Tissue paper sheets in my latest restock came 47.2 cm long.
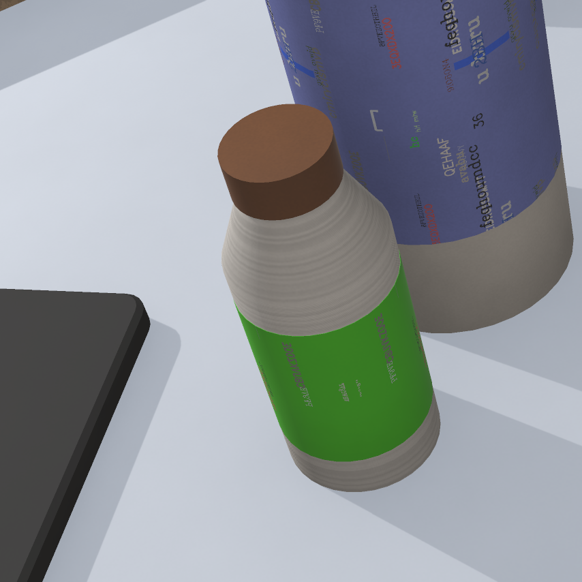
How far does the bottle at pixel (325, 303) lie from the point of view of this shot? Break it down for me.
Real size ≈ 4.6 cm
Edges: (241, 319), (405, 276)
Size in pixels = √((405 − 241)² + (319 − 276)²) = 170 px
Focal length ≈ 1470 px
Depth = focal length × real size / size in pixels = 1470 × 4.6 / 170 = 39.8 cm
